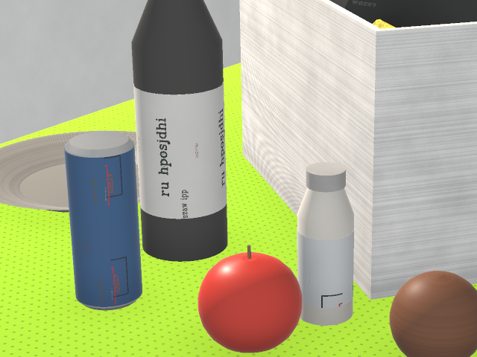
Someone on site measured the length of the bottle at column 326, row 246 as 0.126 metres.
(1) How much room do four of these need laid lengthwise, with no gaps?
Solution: 0.504 metres
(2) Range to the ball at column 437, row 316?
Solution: 0.786 metres
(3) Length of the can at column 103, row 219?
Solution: 0.14 metres
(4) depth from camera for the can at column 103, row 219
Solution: 0.878 metres
